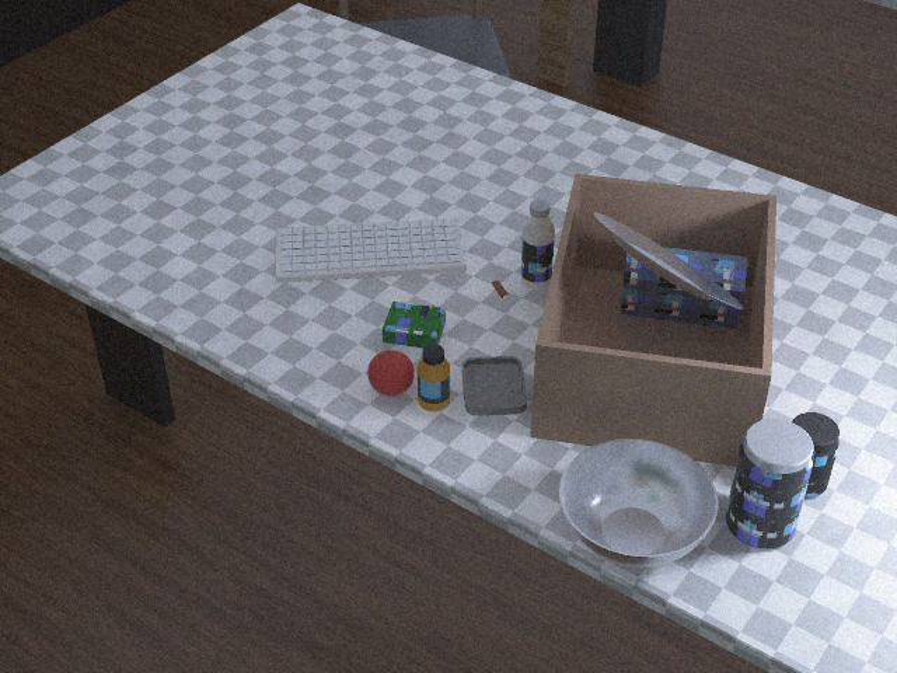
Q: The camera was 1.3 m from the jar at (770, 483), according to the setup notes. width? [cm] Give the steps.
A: Depth ≈ 130.0 cm (as stated)
Endpoints: (735, 474), (805, 492)
Span in pixels = sqrt((805 - 735)^2 + (492 - 474)^2) = 72 px
Focal length ≈ 1320 px
Real span = depth * span in pixels / focal length = 130.0 * 72 / 1320 = 7.1 cm
